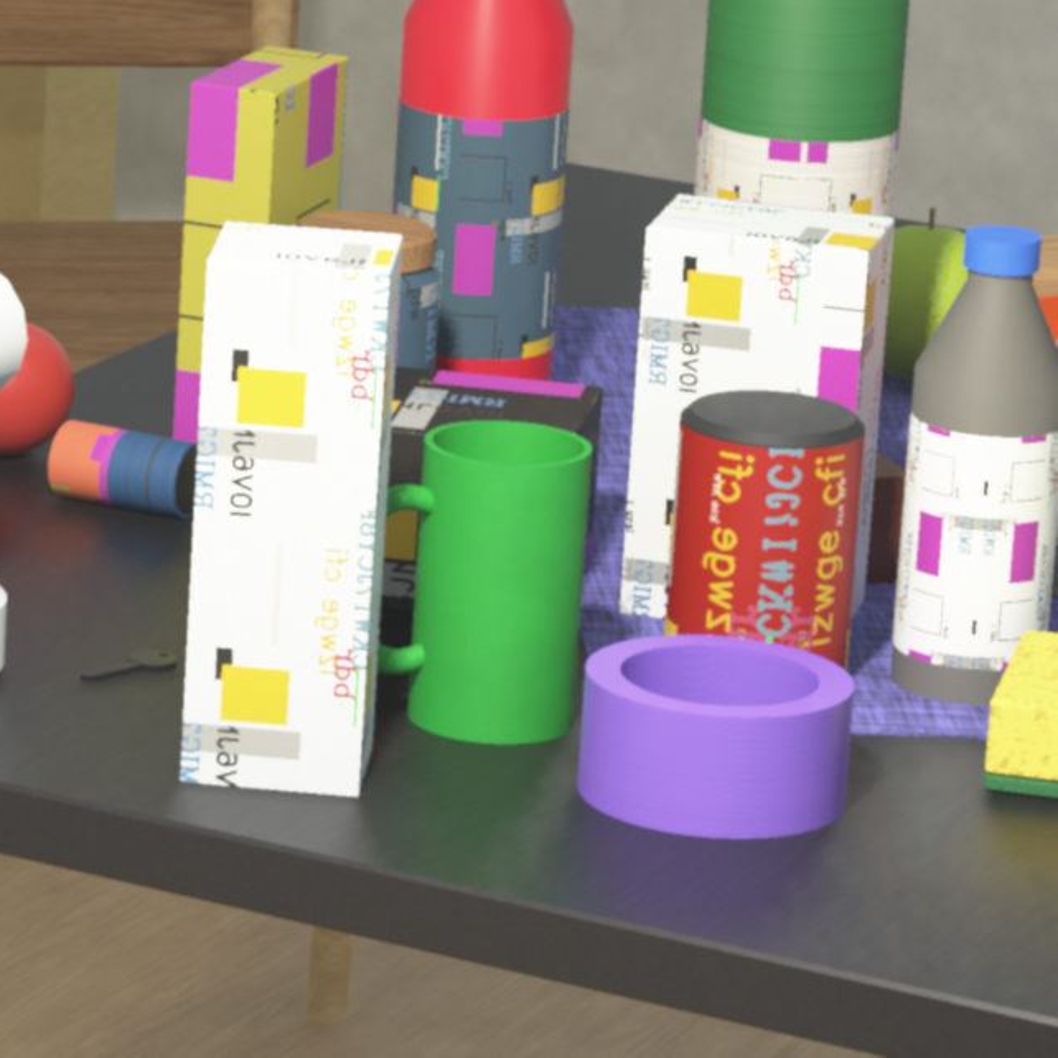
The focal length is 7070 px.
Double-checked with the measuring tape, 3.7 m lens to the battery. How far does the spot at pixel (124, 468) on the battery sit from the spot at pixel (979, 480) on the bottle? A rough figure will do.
0.5 m
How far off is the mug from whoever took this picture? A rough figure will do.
3.3 m
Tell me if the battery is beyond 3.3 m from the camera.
yep
